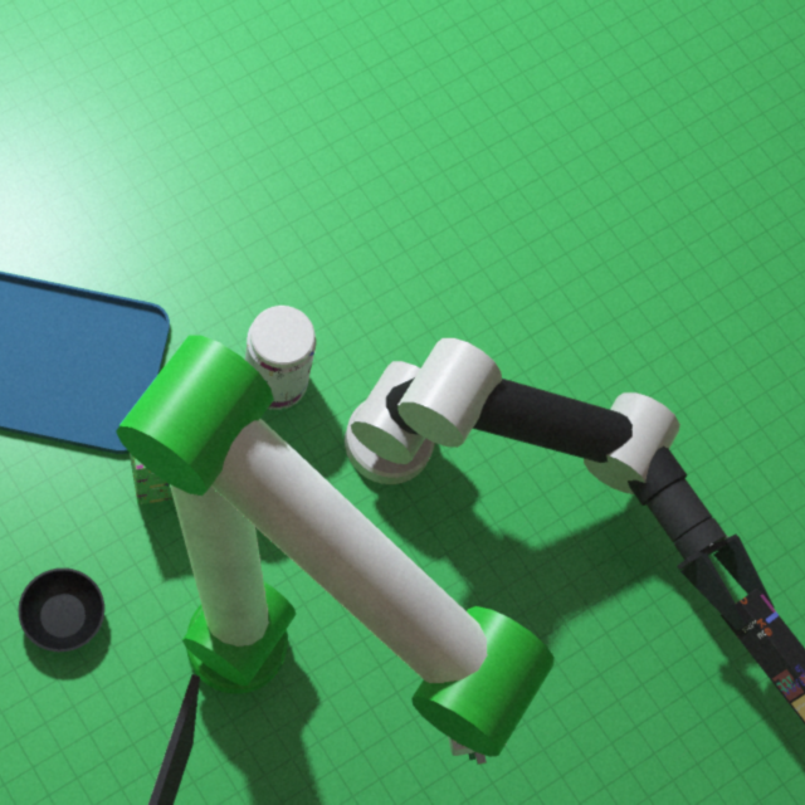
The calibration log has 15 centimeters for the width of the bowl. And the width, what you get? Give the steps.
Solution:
Actual size = 15.0 cm, as given
Answer: 15.0 cm
